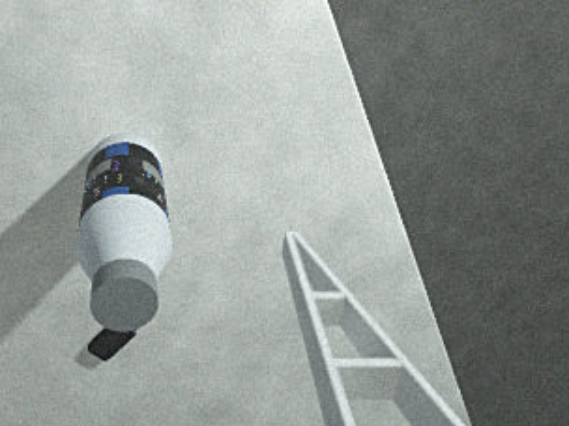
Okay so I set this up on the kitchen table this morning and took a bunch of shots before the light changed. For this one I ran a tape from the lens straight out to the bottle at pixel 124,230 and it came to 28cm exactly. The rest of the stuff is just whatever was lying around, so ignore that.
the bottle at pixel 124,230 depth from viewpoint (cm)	28
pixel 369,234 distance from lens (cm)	49.6
